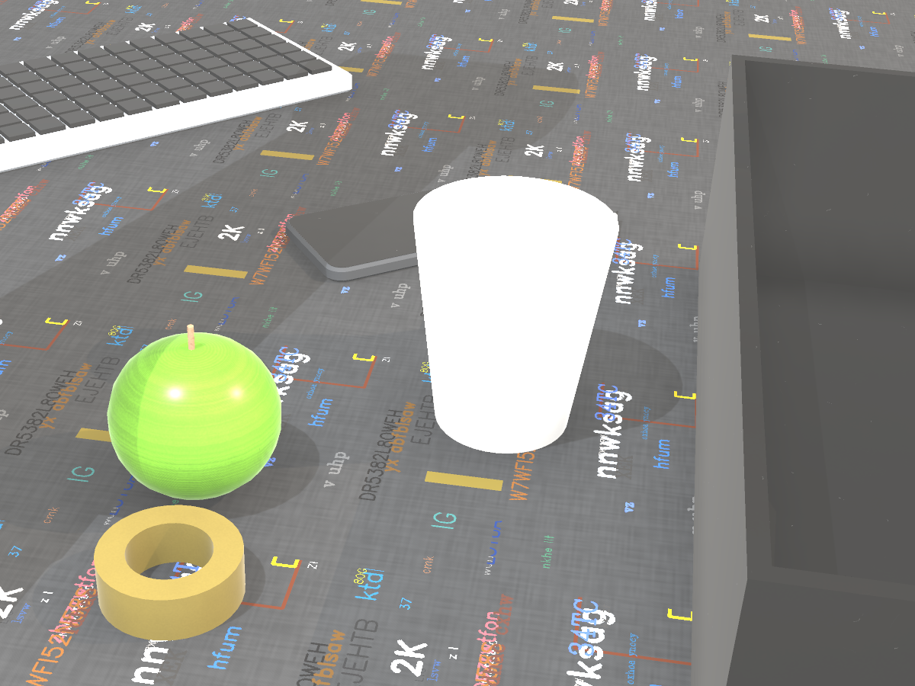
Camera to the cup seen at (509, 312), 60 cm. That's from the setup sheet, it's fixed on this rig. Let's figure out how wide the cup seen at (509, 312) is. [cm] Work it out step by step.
Depth = 60.0 cm (your figure)
Opposite edges: (424, 323), (599, 303)
Span in the image = √((599 − 424)² + (323 − 303)²) = 176 px
Focal length ≈ 1430 px
True span = depth × span in the image / focal length = 60.0 × 176 / 1430 = 7.4 cm
